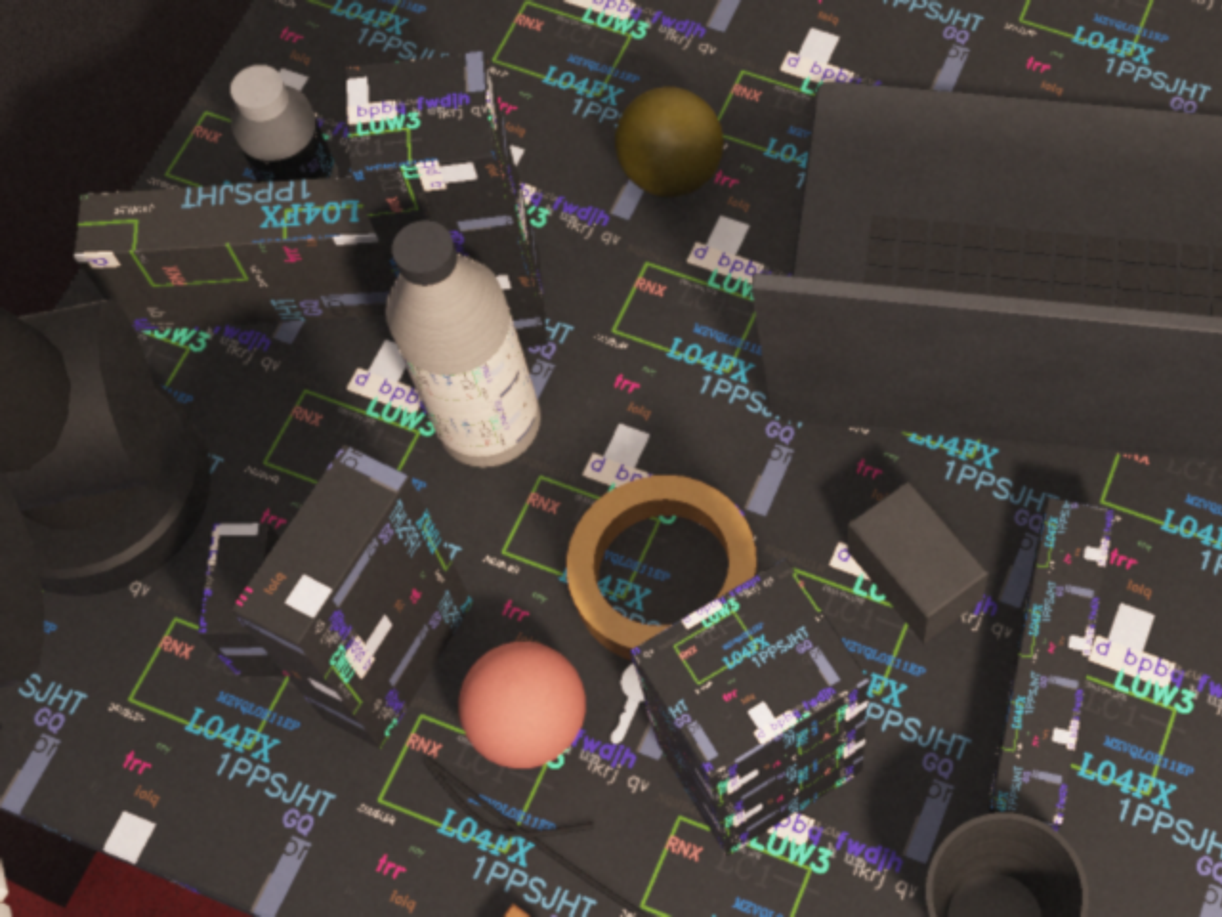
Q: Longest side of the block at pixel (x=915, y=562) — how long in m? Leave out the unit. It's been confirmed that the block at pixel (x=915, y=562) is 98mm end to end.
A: 0.098
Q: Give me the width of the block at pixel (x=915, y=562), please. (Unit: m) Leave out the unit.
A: 0.064
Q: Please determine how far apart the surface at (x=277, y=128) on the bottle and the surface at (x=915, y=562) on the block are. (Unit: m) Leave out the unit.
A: 0.574
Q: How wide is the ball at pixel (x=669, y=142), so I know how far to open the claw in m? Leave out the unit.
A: 0.081
